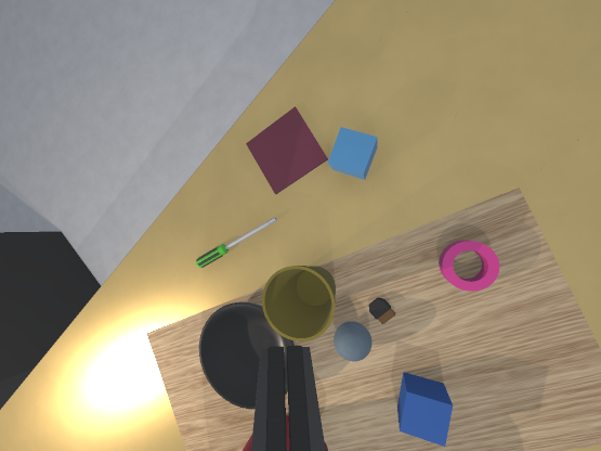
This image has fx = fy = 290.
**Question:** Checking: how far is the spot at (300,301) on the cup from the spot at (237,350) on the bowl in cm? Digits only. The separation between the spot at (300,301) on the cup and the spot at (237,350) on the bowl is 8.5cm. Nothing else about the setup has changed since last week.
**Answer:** 8.5

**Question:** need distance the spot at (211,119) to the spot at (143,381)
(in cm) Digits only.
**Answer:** 72.2

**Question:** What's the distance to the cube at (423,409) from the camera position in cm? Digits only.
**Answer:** 21.7

